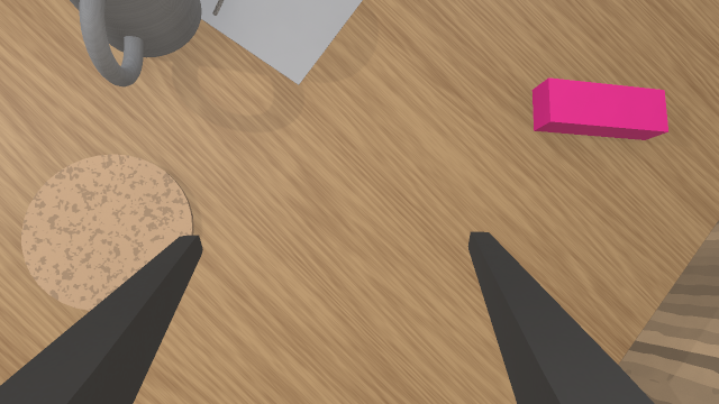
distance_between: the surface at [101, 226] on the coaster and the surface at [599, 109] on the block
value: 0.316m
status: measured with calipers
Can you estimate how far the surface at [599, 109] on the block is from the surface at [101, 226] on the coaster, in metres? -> 0.316m
